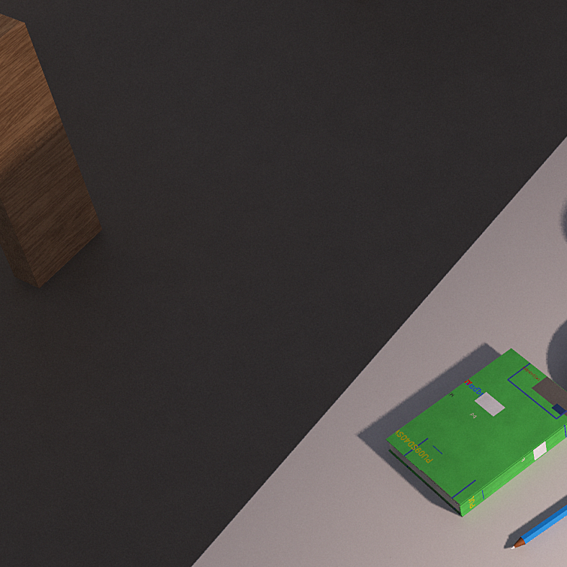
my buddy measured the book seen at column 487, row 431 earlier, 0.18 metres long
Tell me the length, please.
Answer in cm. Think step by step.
True size ~ 18.0 cm (as stated)
Answer: 18.0 cm
